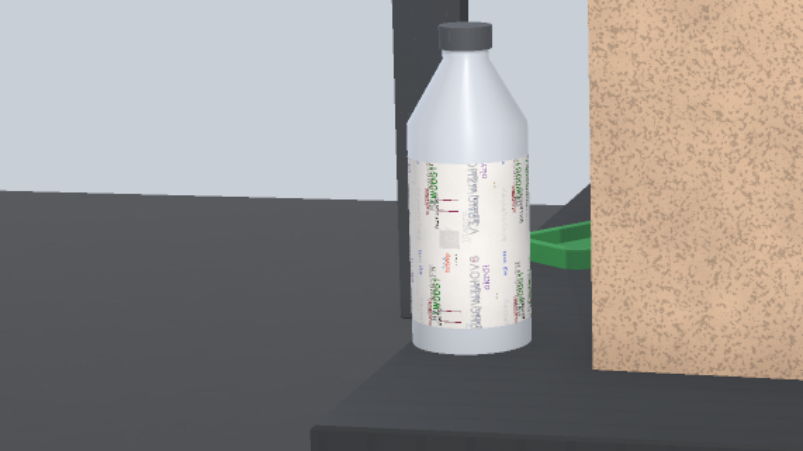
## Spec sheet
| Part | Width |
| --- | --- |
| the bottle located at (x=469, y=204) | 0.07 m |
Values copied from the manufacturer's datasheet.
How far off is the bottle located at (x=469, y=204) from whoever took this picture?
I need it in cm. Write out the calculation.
Real size = 7.0 cm (as stated)
Endpoints: (408, 189), (527, 186)
Apparent size = √((527 - 408)² + (189 - 186)²) = 119 px
Focal length ≈ 2490 px
Depth = focal length · real size / apparent size = 2490 · 7.0 / 119 = 146.5 cm
